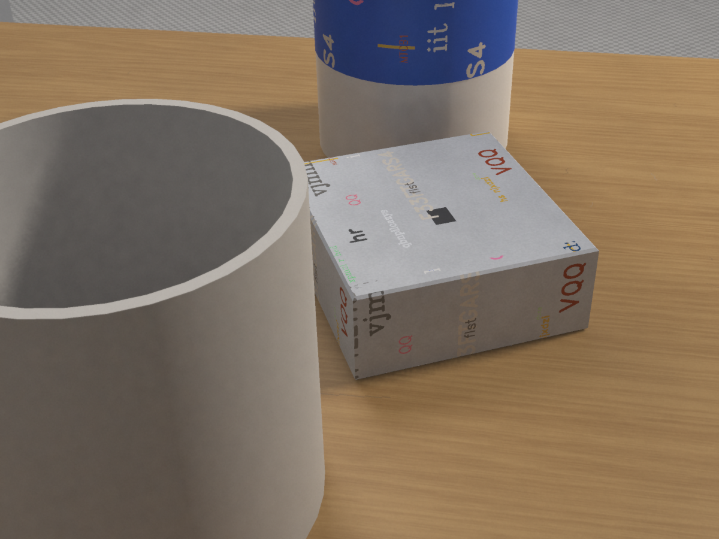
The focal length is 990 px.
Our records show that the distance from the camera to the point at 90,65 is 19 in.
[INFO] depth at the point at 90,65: 19 in
